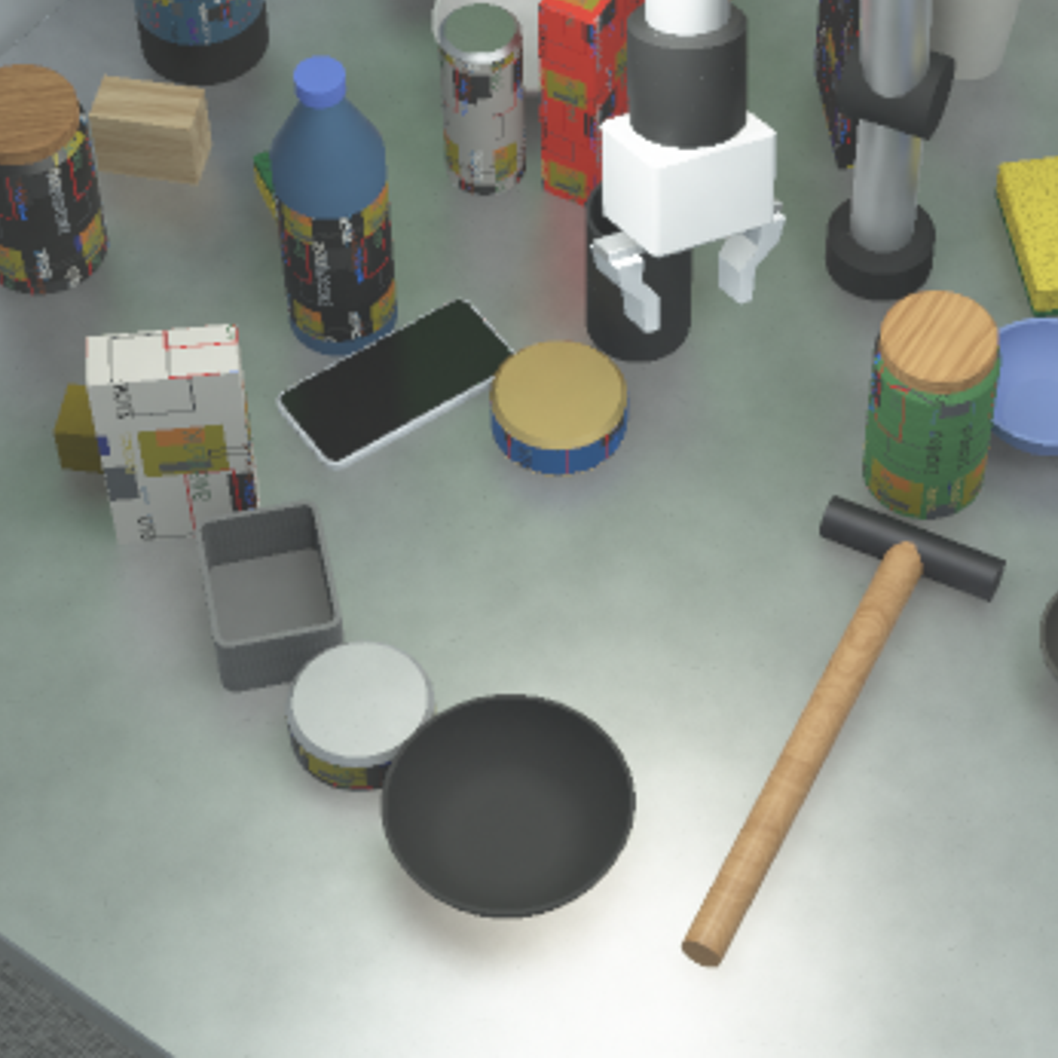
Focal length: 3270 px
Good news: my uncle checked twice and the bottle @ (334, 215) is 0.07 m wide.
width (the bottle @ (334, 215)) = 0.07 m
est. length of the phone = 0.15 m
